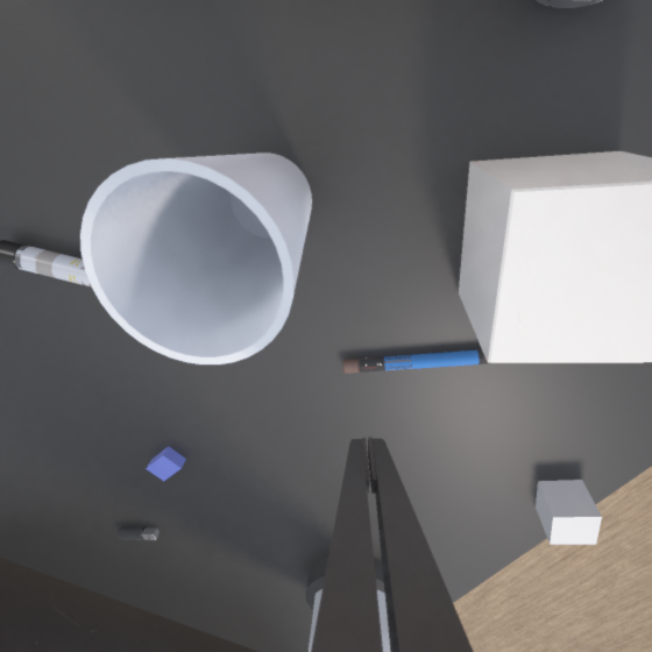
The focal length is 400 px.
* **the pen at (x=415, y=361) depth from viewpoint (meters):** 0.24
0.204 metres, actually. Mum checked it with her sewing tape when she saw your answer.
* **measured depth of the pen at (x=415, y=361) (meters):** 0.204
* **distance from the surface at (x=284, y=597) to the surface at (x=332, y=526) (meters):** 0.113
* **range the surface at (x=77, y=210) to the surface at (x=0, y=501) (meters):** 0.275
